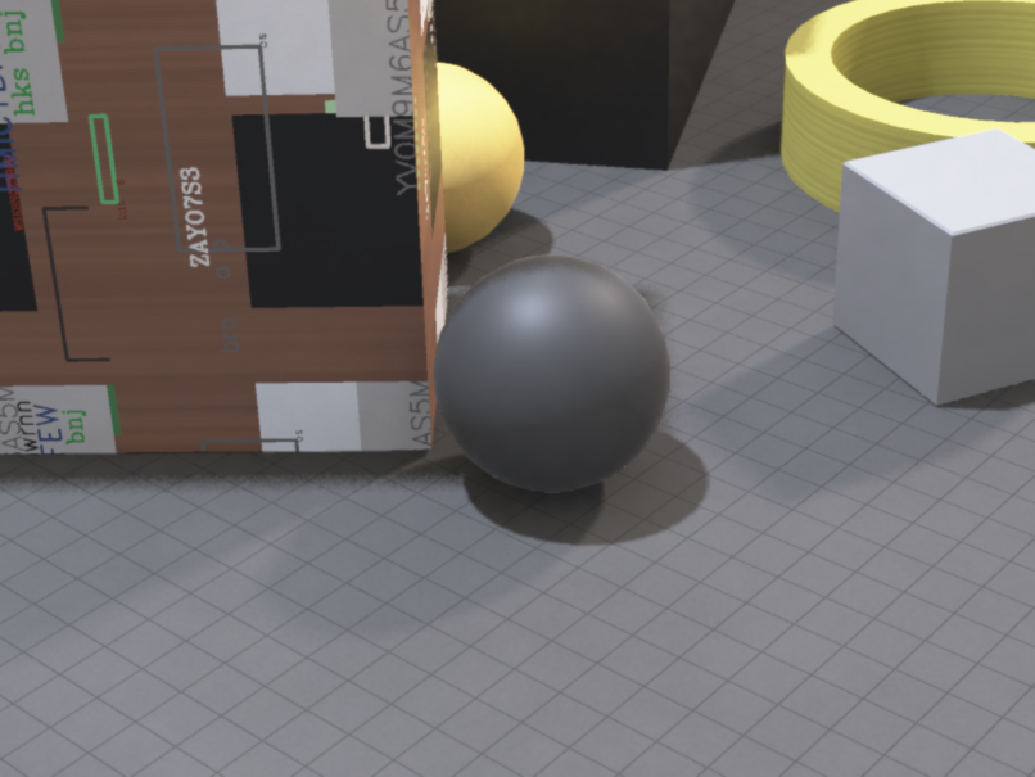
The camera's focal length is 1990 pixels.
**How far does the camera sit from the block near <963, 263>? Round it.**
It's about 0.35 meters away.

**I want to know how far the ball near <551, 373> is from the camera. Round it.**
0.32 meters from the camera.

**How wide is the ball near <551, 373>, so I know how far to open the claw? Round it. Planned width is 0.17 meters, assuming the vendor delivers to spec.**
It's about 0.04 meters across.

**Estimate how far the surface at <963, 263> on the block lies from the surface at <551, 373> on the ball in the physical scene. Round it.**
Around 0.08 meters, point to point.

